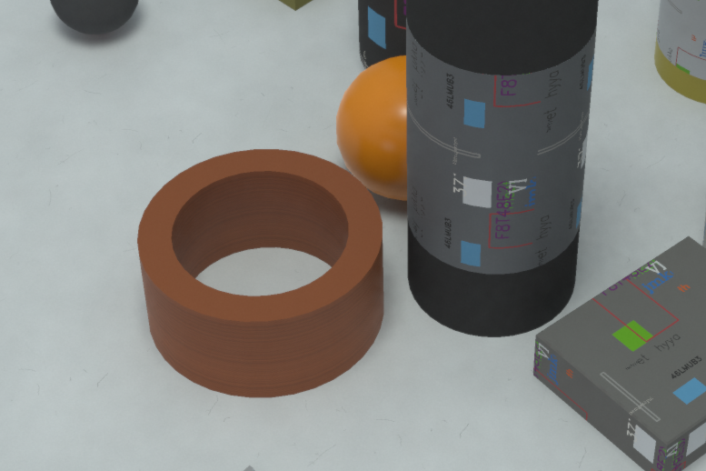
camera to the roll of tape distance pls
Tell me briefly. About 79.6 cm.
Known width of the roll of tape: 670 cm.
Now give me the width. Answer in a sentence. Roughly 10.1 cm. The 670 cm figure must have the wrong number or unit.
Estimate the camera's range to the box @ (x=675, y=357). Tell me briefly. 80.6 cm.
